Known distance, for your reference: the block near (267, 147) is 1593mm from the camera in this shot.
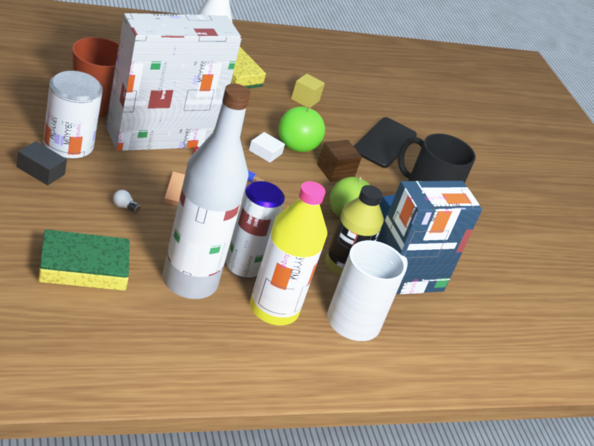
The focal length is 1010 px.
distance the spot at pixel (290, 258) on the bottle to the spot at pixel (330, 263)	190mm.
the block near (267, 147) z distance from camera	1593mm.
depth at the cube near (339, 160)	1576mm.
